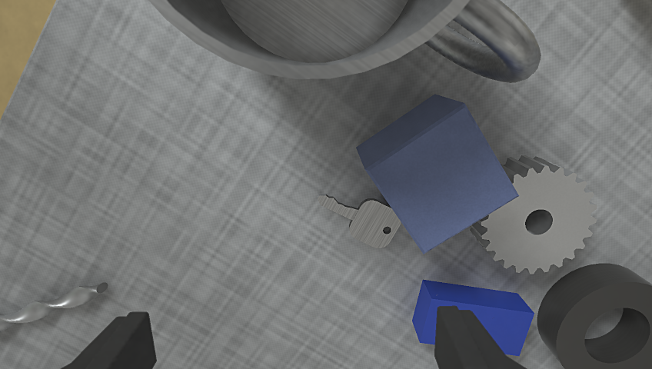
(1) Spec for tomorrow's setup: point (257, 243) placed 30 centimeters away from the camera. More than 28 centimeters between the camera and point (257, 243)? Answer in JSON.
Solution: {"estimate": false}
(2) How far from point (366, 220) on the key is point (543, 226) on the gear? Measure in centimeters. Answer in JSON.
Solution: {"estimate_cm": 8}
